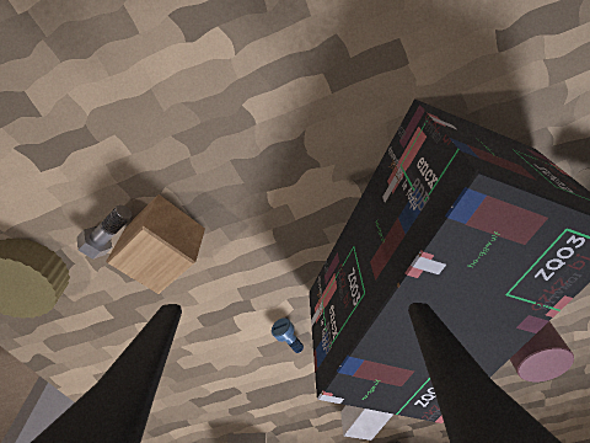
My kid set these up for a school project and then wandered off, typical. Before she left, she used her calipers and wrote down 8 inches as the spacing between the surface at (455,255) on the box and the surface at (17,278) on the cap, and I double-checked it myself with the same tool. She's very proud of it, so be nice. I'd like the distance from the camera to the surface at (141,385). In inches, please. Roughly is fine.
4

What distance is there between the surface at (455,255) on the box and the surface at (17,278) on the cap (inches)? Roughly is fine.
8

